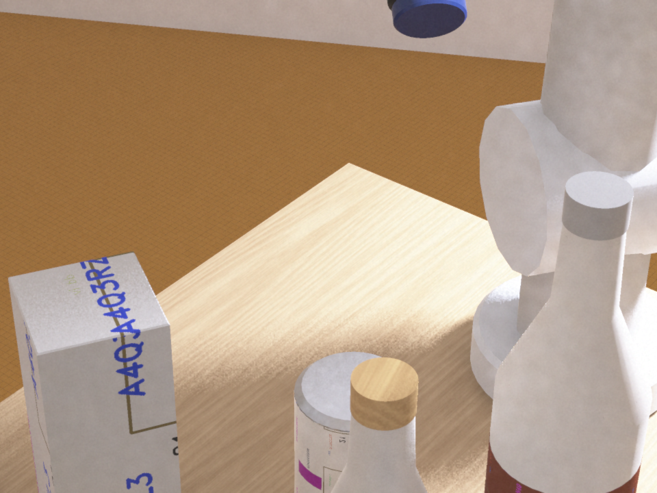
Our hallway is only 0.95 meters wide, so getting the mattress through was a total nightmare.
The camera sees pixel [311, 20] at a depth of 2.953 meters.
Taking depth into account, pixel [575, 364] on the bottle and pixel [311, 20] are 2.315 meters apart.
